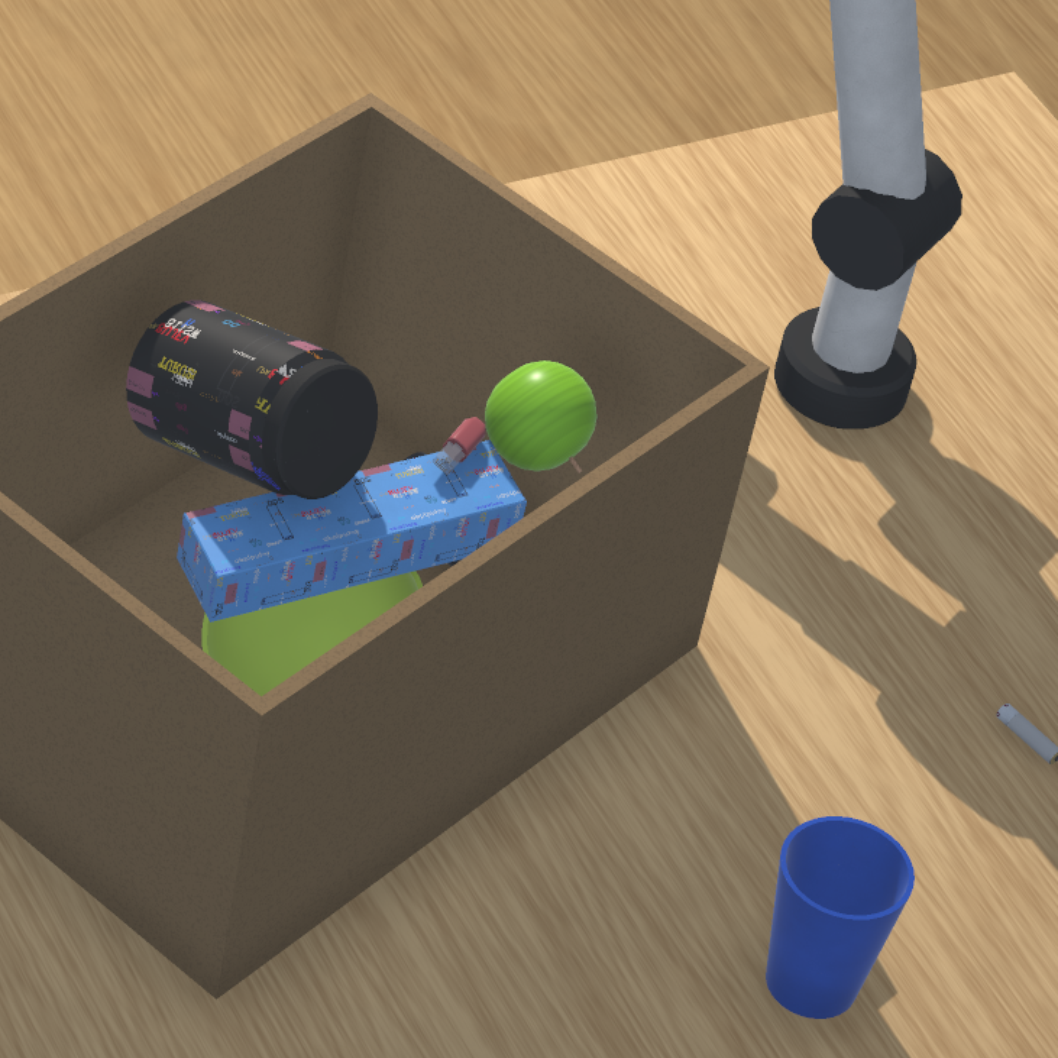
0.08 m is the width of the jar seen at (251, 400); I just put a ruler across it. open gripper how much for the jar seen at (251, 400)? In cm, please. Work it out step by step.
Physical size = 8.0 cm (your figure)
So the width is 8.0 cm.
